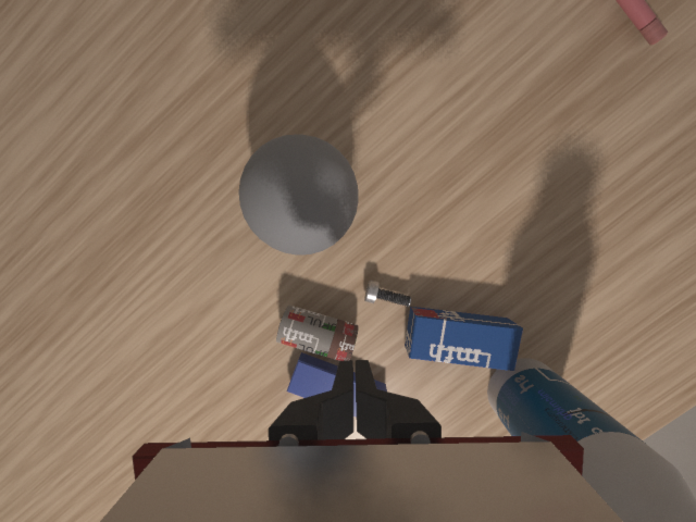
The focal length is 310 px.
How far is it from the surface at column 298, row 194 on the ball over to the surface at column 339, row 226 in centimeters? About 2.9 cm.
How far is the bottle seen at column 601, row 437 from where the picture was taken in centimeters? About 14.5 cm.
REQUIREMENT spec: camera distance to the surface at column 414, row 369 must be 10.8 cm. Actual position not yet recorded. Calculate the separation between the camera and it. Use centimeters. About 22.7 cm.
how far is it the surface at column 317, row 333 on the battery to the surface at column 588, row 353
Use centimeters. About 19.3 cm.
